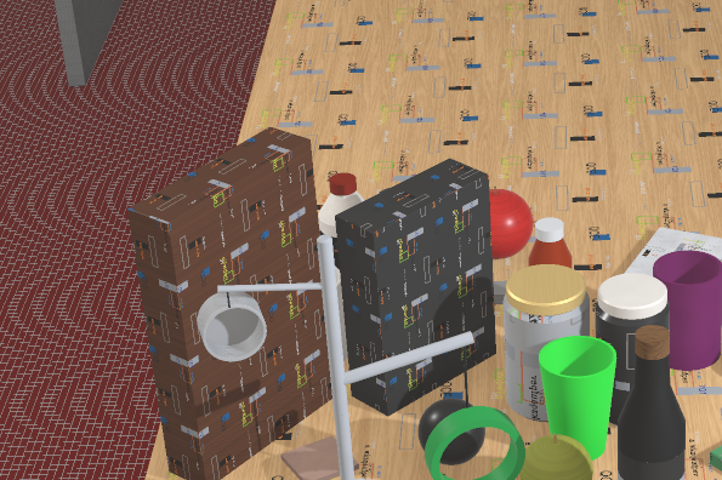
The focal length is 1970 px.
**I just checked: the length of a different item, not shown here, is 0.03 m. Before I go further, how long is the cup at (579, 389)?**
0.1 m

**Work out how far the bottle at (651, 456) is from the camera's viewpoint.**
1.74 m

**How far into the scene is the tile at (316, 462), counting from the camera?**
1.97 m

